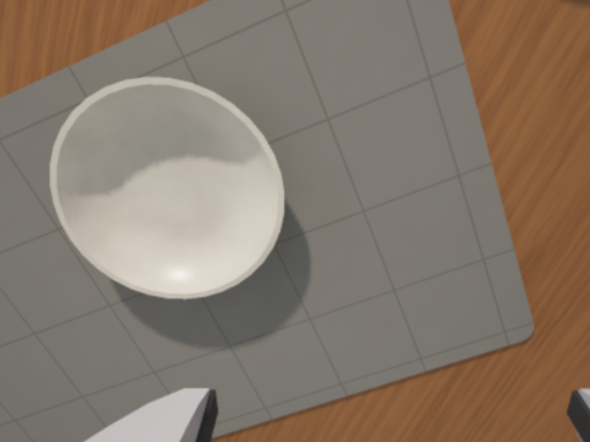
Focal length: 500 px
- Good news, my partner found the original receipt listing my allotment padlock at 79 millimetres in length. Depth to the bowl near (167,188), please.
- 264 millimetres
